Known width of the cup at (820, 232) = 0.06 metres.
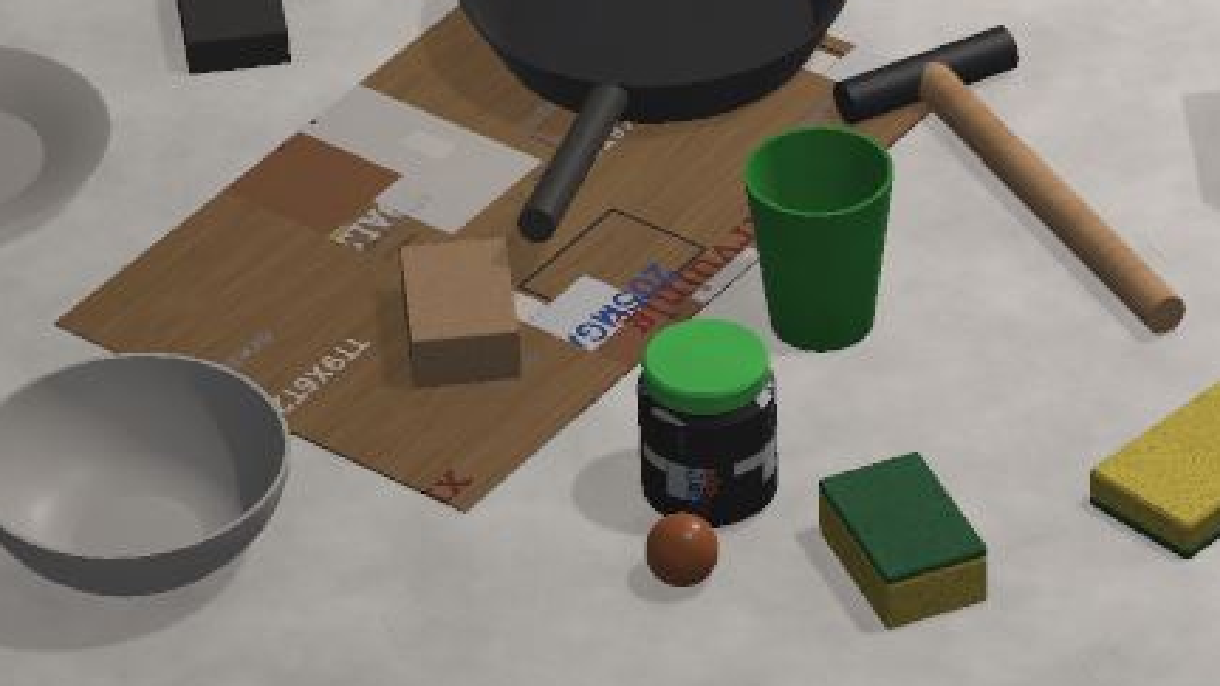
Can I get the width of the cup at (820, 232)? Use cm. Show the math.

Physical size ≈ 6.0 cm (from the question)
So the width is 6.0 cm.
